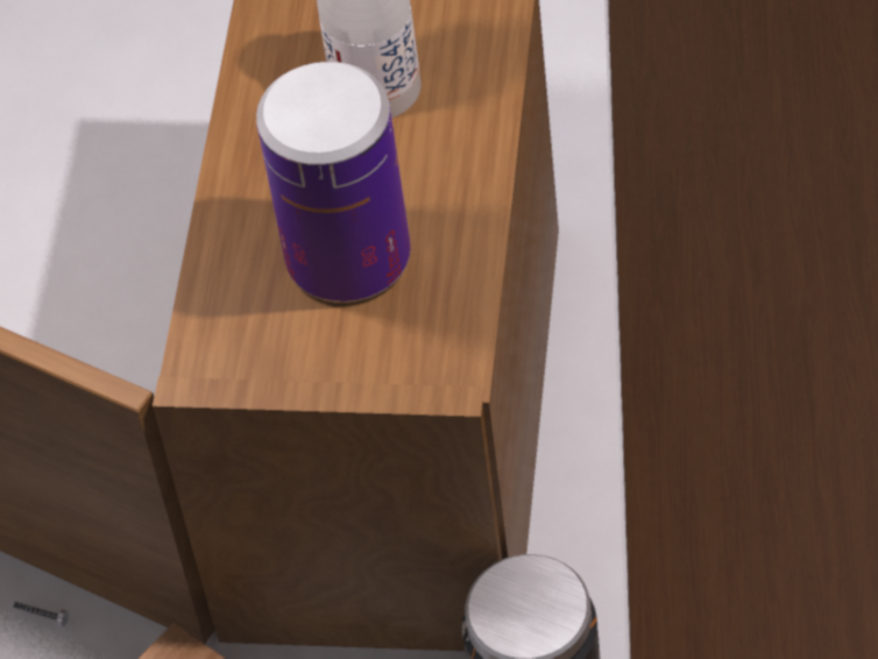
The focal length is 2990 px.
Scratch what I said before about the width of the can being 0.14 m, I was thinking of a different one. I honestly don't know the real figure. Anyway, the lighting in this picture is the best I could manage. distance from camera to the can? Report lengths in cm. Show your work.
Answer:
Actual size ≈ 6.4 cm
Endpoints: (270, 191), (398, 172)
Size in the image = √((398 - 270)² + (191 - 172)²) = 129 px
Distance from the camera = focal length × actual size / size in the image = 2990 × 6.4 / 129 = 148.3 cm
